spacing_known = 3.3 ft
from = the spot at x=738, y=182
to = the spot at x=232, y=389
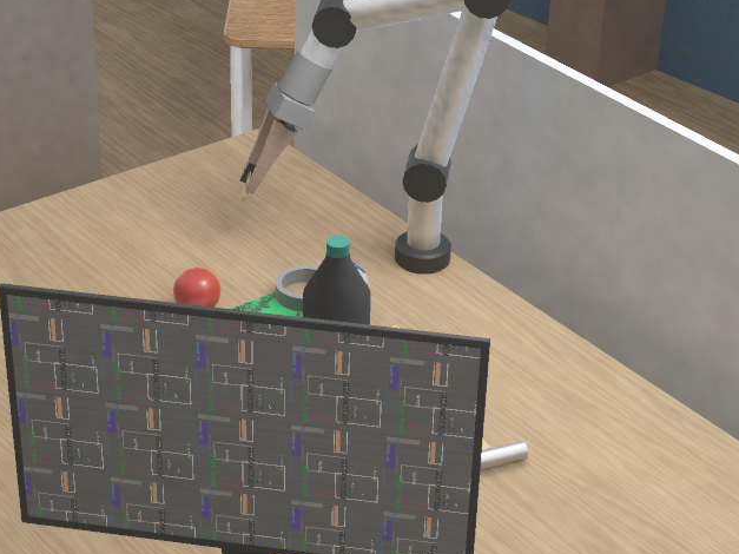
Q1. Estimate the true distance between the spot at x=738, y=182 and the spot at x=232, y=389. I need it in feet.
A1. 3.3

